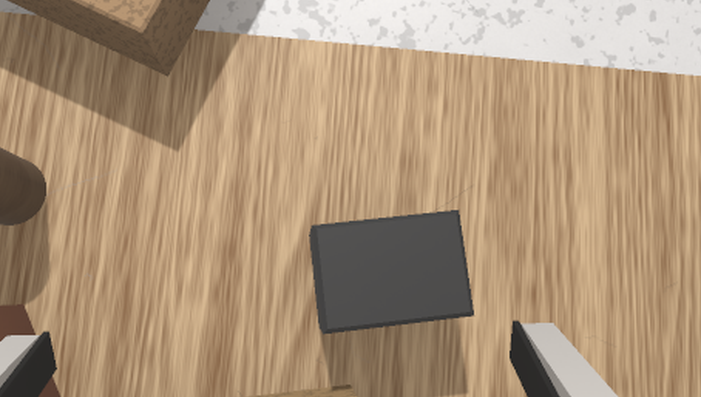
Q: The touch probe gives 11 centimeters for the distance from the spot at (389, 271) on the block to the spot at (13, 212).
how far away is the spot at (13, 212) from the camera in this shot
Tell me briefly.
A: 17.6 centimeters.
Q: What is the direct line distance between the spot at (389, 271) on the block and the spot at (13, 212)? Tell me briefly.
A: I get 11 centimeters.
